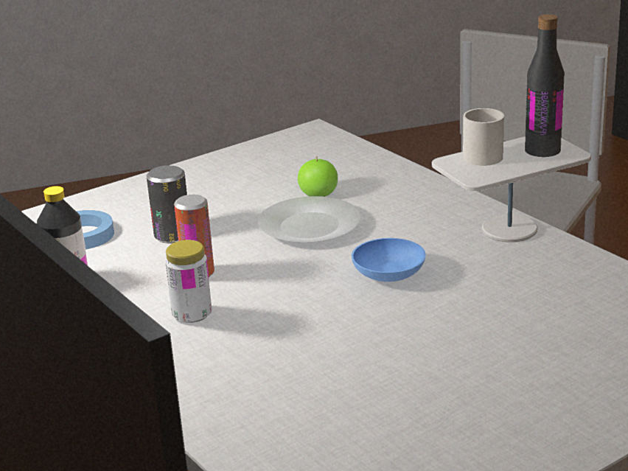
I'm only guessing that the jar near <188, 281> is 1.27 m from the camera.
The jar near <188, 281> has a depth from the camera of 1.76 m.
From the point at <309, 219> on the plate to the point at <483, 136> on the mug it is 0.36 m.
